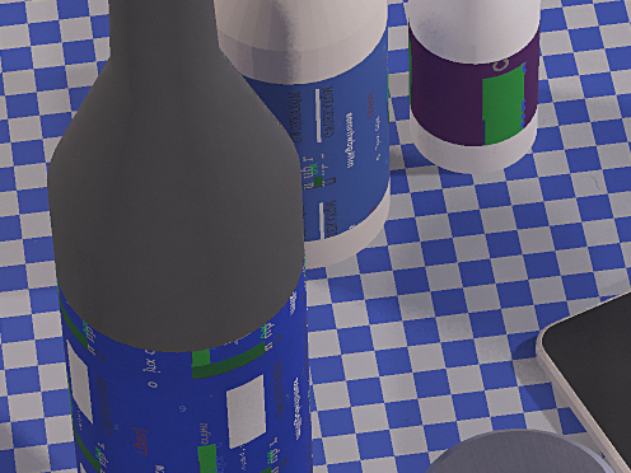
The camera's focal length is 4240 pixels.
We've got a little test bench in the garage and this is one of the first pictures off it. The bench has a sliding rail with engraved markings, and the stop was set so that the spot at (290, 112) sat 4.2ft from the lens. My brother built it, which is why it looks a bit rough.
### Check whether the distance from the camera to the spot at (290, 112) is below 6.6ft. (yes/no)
Yes.

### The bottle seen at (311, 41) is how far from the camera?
4.1ft.

